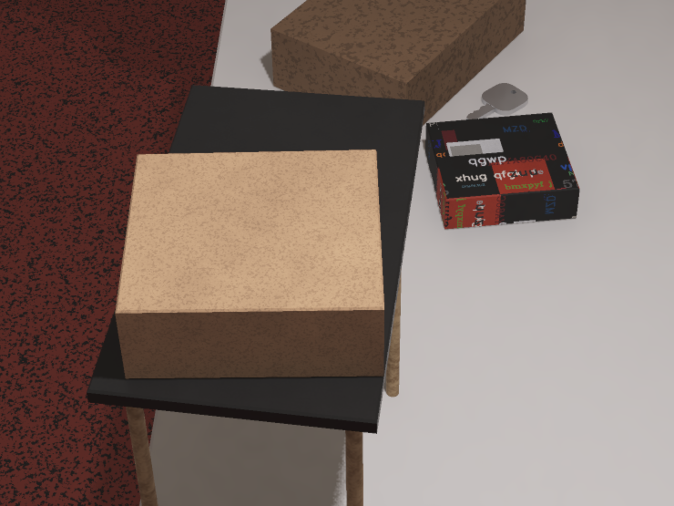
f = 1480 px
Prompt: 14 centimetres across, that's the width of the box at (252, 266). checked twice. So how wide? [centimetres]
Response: 14cm

